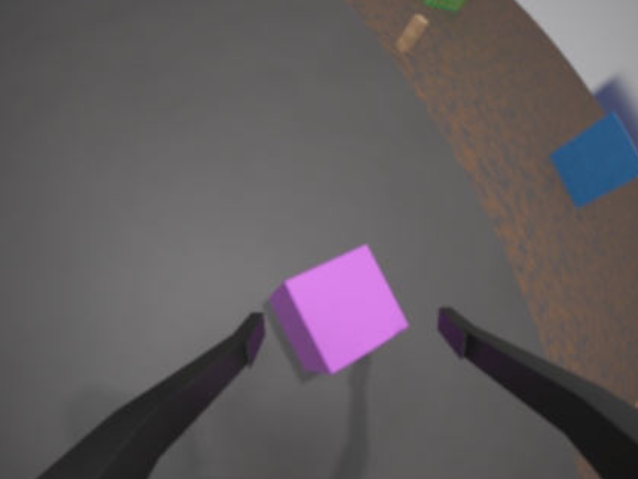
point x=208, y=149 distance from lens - 240 mm
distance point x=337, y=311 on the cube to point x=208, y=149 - 160 mm
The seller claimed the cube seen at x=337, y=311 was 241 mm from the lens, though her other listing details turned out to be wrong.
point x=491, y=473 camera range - 217 mm
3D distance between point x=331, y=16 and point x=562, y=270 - 1630 mm
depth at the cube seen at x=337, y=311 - 172 mm
